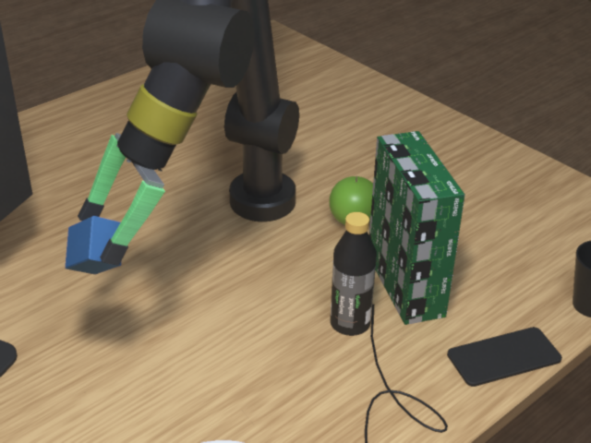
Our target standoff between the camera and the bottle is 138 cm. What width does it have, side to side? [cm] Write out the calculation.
Depth: about 122.9 cm
Endpoints: (333, 272), (374, 275)
Size in pixels = sqrt((374 - 333)^2 + (275 - 272)^2) = 41 px
Focal length: about 930 px
Physical size = depth * size in pixels / focal length = 122.9 * 41 / 930 = 5.4 cm
